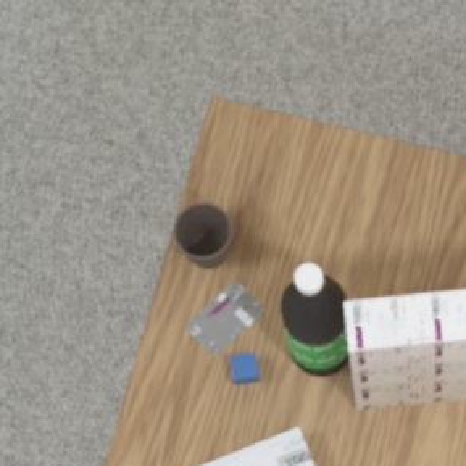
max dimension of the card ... 8cm
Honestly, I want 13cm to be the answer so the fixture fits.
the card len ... 8cm
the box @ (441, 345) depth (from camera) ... 241cm
